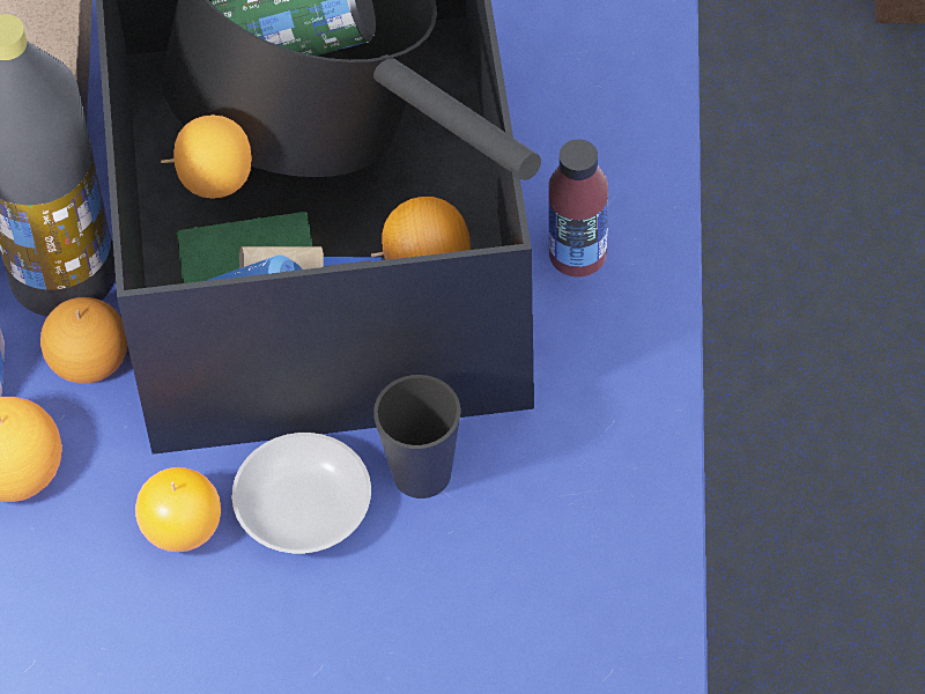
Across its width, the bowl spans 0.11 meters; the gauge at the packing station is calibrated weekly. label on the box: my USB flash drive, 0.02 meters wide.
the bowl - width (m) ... 0.11
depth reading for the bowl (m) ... 2.45
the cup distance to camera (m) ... 2.45
